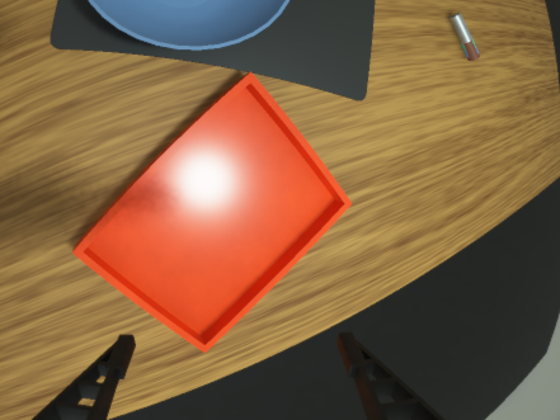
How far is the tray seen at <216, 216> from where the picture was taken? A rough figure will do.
32 centimetres
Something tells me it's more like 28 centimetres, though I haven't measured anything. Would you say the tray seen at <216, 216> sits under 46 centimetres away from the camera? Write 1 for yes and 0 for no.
1
